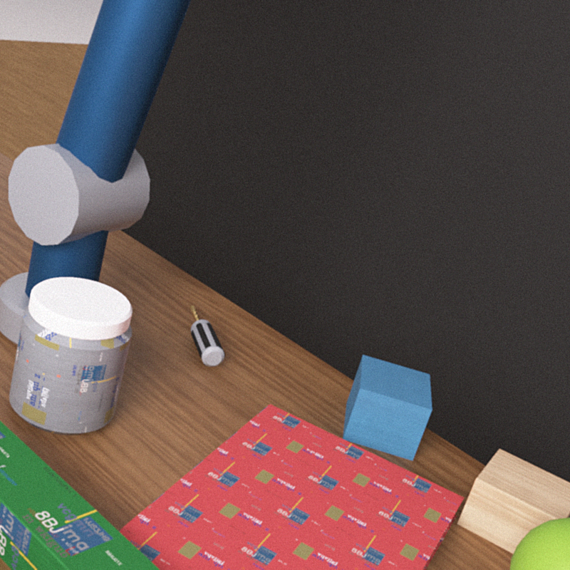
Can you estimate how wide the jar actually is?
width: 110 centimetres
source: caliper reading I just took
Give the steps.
110 centimetres can't be right, so I'll go by the picture.
Distance from the camera ~ 70.8 cm
Opposite edges: (17, 347), (124, 365)
Apparent size = sqrt((124 - 17)**2 + (365 - 347)**2) = 109 px
Focal length ~ 950 px
True size = distance from the camera * apparent size / focal length = 70.8 * 109 / 950 = 8.1 cm
